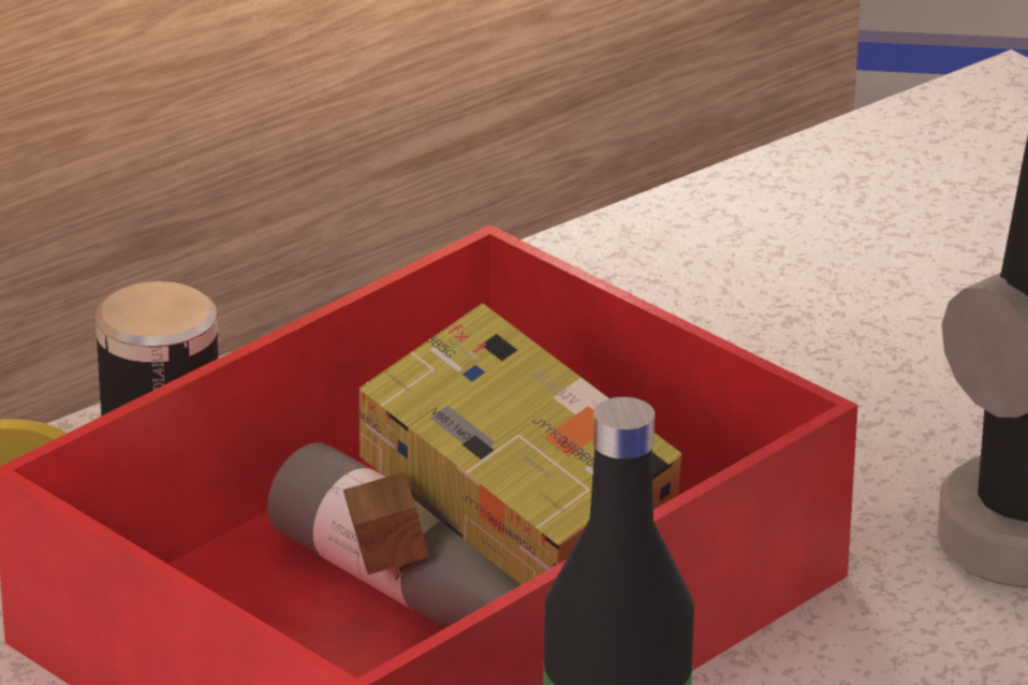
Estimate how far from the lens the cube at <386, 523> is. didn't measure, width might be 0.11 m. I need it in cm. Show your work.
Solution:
Actual size ≈ 3.7 cm
Edges: (355, 532), (417, 514)
Size in the image = sqrt((417 - 355)^2 + (532 - 514)^2) = 65 px
Focal length ≈ 4030 px
Distance from the camera = focal length * actual size / size in the image = 4030 * 3.7 / 65 = 229.4 cm
